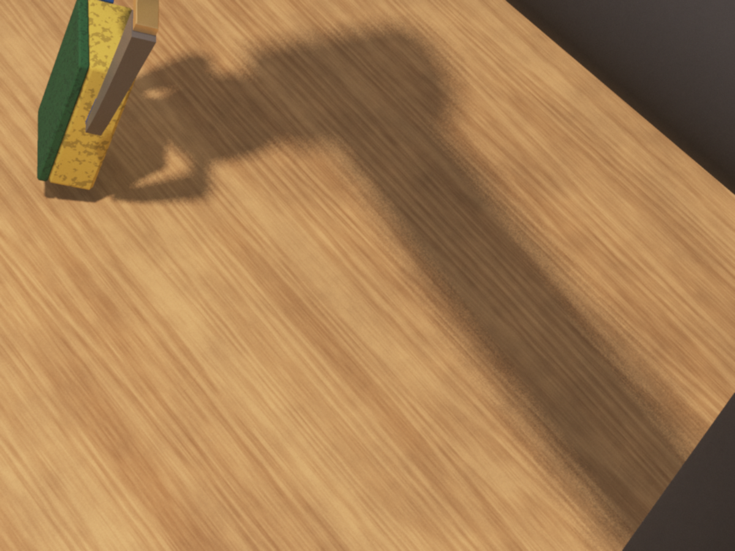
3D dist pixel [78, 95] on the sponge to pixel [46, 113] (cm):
6
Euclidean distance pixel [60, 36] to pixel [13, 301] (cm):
23
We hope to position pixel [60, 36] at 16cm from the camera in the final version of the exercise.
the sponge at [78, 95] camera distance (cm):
87
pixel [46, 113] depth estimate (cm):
93
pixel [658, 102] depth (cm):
42
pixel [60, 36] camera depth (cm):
103
